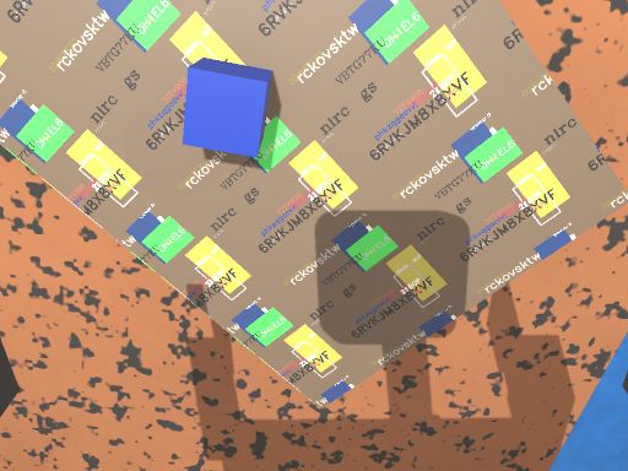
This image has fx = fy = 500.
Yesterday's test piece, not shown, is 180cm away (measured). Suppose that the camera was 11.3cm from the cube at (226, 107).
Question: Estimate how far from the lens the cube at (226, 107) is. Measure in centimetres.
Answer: 11.3

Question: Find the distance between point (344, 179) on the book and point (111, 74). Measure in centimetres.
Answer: 6.6

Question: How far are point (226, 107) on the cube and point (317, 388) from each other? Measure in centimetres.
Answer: 10.3

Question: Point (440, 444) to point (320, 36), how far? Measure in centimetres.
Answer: 17.5

